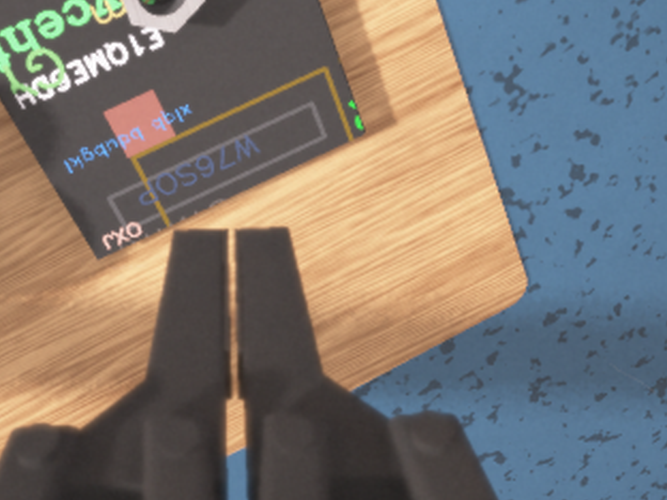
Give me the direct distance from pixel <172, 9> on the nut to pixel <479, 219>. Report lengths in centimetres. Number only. 18.4
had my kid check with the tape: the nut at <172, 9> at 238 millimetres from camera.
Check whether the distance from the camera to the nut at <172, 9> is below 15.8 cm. no
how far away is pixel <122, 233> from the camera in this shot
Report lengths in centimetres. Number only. 28.9
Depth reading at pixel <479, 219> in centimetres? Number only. 36.3
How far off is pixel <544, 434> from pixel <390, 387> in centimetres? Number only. 11.2
